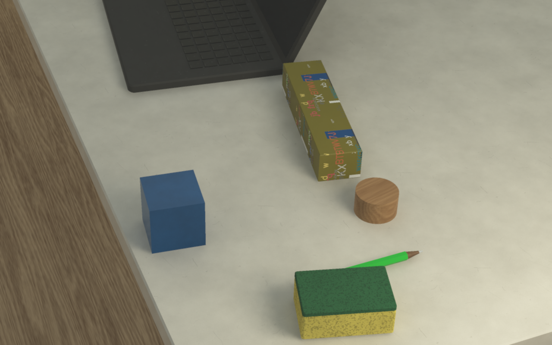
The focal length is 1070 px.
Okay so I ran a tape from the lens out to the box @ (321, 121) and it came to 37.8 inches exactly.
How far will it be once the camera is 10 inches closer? 27.8 inches
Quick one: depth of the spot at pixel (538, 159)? Around 38.3 inches
